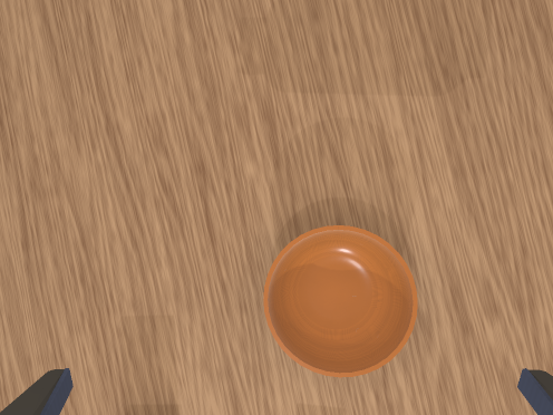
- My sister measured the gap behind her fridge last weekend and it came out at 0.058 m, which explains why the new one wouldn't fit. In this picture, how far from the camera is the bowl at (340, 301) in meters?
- about 0.32 m
